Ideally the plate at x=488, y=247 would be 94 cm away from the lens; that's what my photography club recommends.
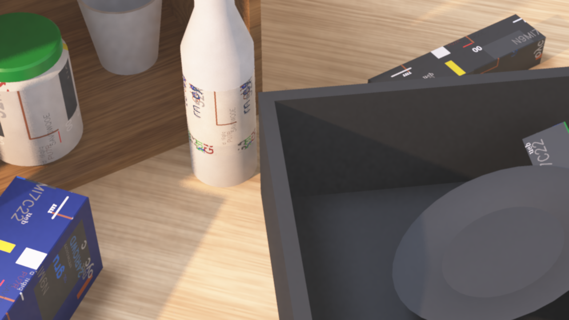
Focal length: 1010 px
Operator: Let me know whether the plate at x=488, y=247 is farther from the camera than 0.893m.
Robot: no
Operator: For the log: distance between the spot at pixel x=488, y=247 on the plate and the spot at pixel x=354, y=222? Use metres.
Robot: 0.143m
